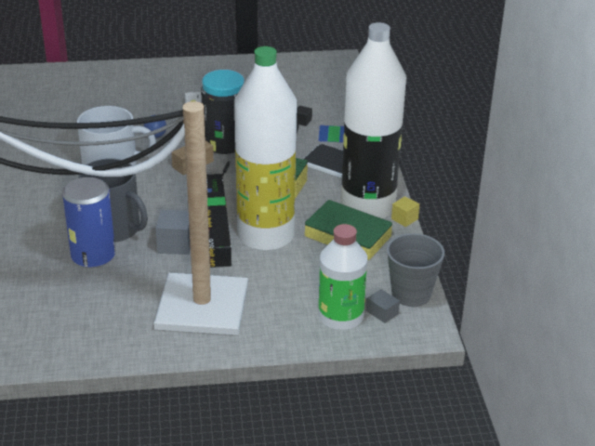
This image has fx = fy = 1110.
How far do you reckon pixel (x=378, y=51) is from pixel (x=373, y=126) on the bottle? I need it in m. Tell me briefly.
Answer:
approx 0.1 m
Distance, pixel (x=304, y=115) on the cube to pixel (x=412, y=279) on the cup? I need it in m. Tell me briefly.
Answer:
That's roughly 0.5 m.
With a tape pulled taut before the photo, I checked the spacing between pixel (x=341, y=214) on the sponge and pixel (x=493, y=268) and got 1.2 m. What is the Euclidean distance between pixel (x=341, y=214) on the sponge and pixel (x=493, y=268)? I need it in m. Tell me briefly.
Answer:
I get 1.2 m.
